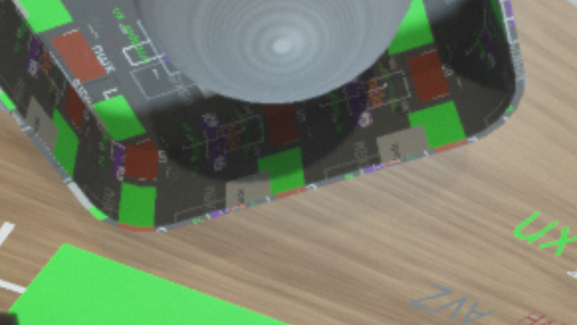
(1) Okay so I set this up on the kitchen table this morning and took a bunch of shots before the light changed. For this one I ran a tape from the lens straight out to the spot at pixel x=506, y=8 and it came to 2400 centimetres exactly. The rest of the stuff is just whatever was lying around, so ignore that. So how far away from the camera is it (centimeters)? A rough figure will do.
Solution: Roughly 21 centimetres. The 2400 centimetres figure must have the wrong number or unit.
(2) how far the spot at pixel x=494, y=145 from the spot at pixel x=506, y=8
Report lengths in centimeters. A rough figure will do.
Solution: About 10 centimetres.
